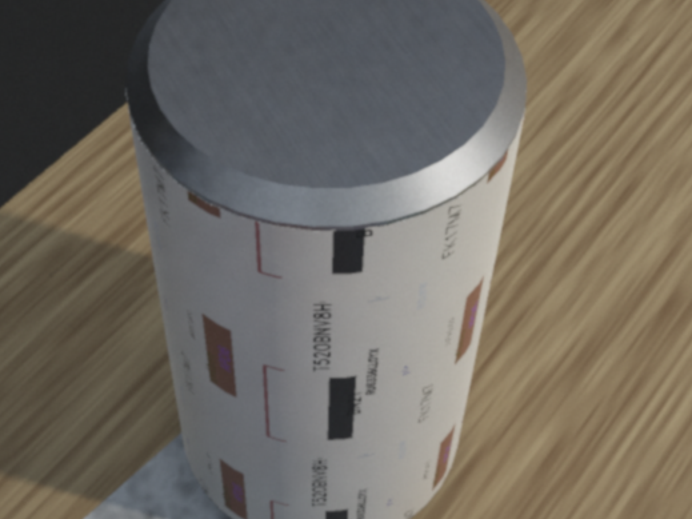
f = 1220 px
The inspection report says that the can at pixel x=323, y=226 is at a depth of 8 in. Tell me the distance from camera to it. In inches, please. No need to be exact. 8 in
